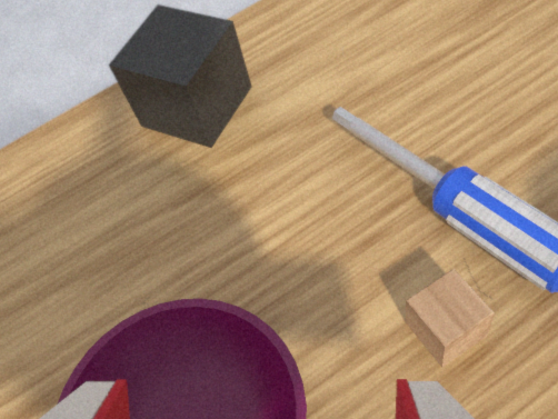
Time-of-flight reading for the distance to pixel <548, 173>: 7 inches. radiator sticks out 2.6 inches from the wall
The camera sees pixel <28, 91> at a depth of 41 inches.
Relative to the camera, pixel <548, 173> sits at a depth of 7 inches.
